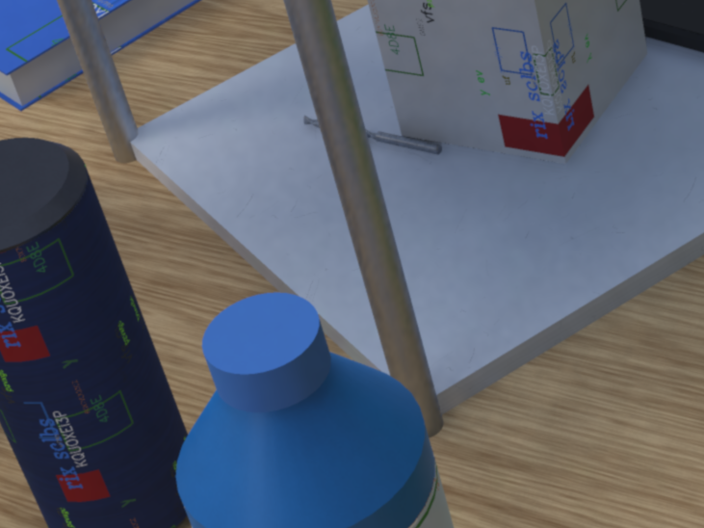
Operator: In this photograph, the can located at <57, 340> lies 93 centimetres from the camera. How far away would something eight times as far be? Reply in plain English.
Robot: Going by the figure you gave, it's 744 centimetres.
